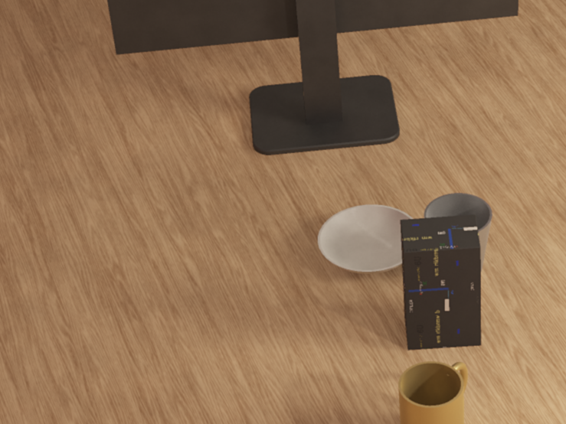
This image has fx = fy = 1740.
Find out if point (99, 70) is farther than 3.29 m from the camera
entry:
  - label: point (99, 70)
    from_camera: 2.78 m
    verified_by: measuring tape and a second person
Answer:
Nope.
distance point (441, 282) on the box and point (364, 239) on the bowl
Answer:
0.26 m.
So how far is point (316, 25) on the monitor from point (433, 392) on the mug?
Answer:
0.64 m.
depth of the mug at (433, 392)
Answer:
2.11 m.
